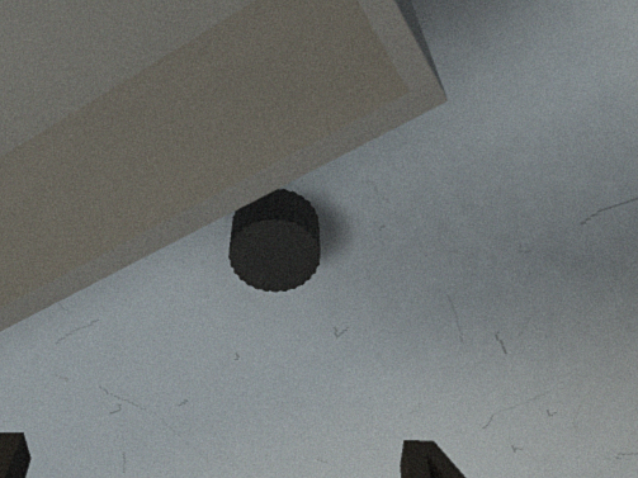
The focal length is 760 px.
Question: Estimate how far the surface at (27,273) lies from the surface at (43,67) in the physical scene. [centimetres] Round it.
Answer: 7

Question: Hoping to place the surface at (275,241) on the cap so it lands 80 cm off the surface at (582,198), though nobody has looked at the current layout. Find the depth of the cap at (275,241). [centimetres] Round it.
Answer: 18

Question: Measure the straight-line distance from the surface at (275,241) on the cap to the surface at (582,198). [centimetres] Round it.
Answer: 8

